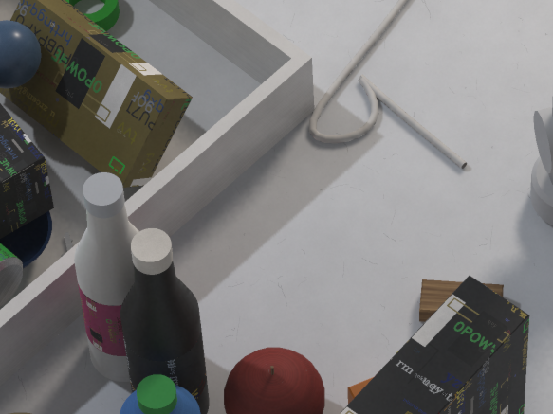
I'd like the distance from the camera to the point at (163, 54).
2.65 meters.

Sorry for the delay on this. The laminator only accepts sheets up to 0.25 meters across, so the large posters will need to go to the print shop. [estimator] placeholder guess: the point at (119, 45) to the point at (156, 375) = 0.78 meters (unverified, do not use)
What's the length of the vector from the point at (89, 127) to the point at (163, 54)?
0.13 meters.

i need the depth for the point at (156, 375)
2.32 meters.

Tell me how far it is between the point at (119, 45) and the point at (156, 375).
0.36 meters.

